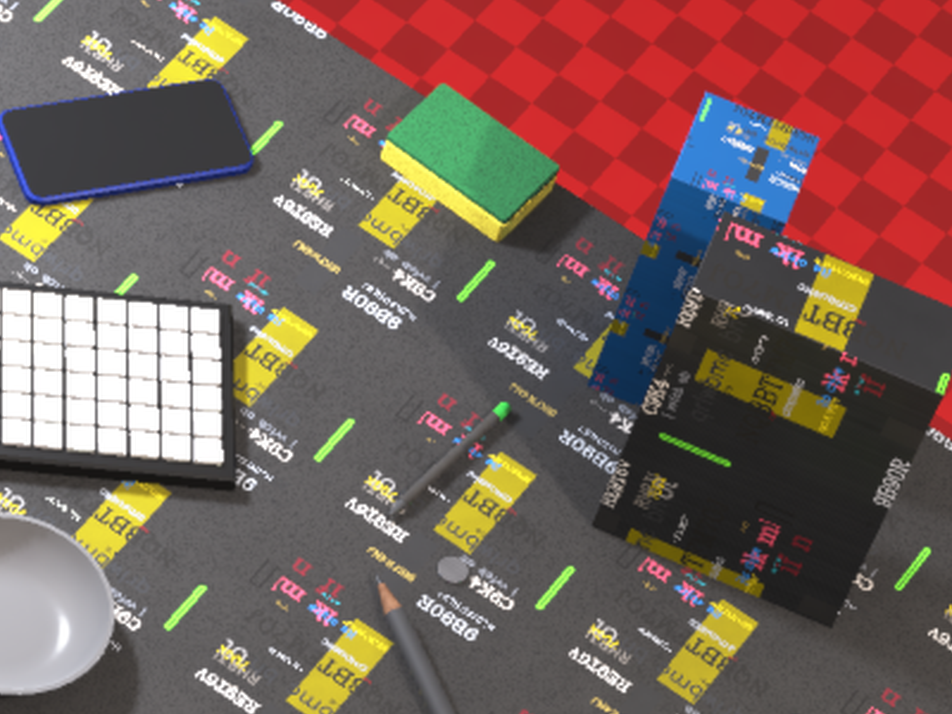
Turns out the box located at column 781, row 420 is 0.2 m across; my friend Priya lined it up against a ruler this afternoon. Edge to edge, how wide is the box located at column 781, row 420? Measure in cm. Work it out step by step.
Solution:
Physical size = 20.0 cm (as stated)
There's nothing to calculate: the width is 20.0 cm.
